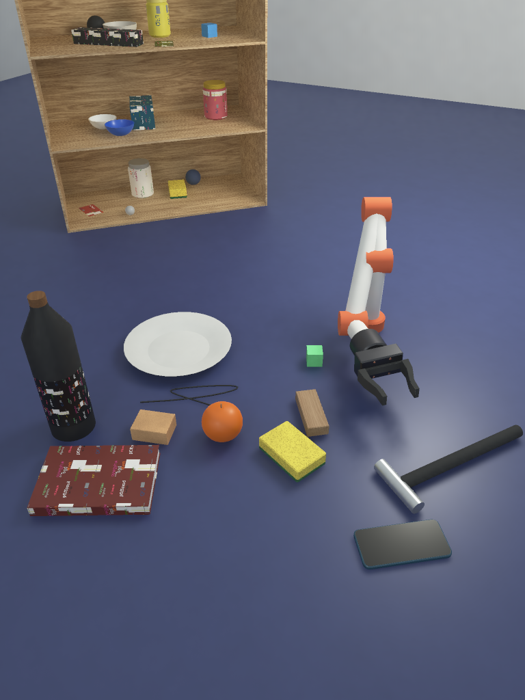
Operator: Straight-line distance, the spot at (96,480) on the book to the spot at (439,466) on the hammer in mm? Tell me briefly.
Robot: About 620 mm.
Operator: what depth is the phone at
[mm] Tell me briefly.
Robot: About 940 mm.
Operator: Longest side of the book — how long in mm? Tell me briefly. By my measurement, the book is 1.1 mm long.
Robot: 1.1 mm can't be right. It looks like about 211 mm.
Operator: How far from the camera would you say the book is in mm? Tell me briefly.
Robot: The book sits about 1028 mm away.
